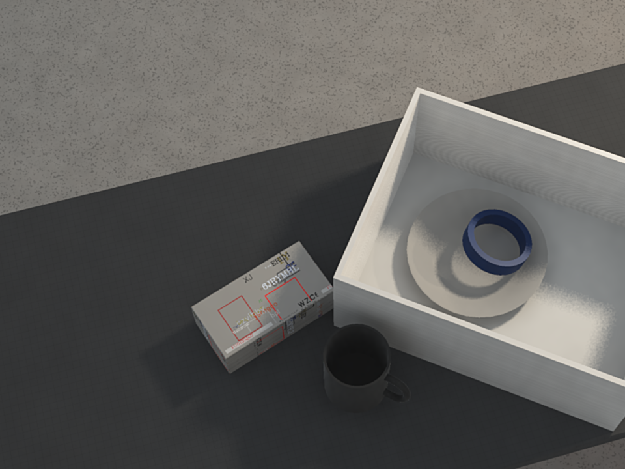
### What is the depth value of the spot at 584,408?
1.51 meters.

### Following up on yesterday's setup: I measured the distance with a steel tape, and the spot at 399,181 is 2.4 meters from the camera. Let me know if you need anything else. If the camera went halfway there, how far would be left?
1.2 meters.

